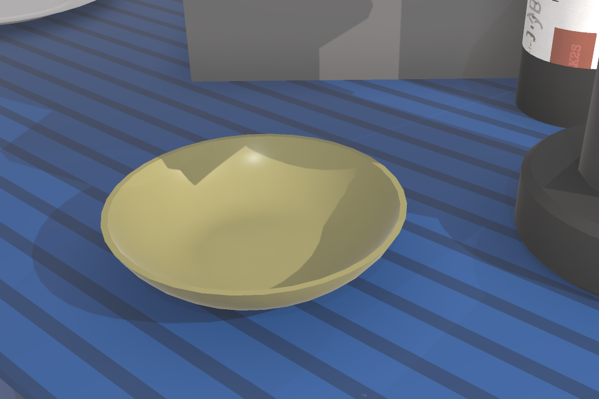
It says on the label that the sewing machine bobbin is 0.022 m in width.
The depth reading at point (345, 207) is 0.387 m.
